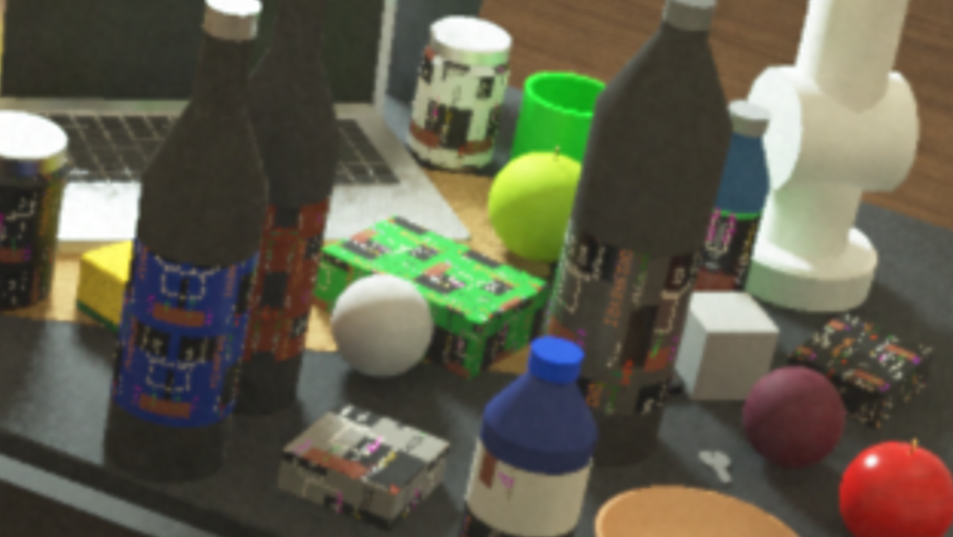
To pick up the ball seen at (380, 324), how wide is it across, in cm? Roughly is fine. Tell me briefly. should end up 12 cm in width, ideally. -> My estimate is 6 cm.
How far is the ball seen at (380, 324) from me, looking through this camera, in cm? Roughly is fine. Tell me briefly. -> Somewhere near 190 cm.
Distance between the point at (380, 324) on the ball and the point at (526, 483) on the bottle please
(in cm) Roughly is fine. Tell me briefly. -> Around 25 cm.
